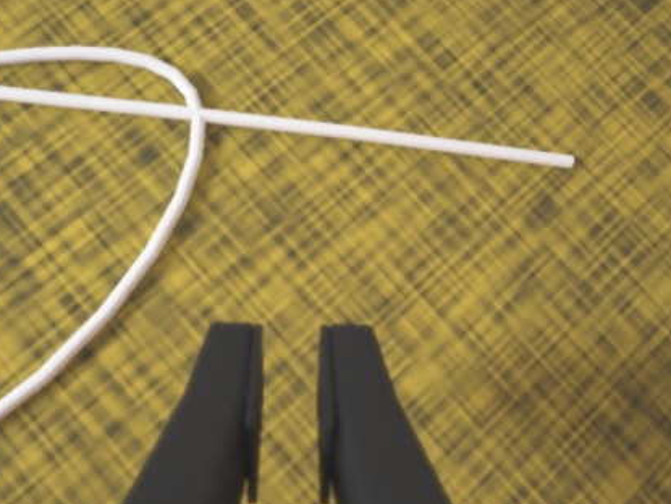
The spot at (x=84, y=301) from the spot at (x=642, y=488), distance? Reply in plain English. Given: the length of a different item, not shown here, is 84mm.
Estimated: 135mm.
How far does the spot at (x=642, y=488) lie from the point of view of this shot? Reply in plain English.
Maybe 159mm.
